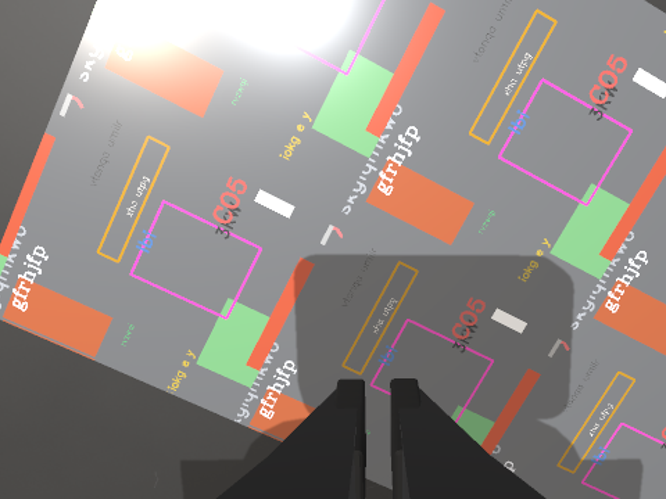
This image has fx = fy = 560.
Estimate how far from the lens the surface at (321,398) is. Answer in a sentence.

Its depth is about 16.6 cm.

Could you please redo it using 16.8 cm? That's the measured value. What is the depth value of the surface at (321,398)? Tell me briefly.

16.8 cm from the camera.

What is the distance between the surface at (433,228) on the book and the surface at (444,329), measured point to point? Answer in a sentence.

It comes to 3.1 cm.

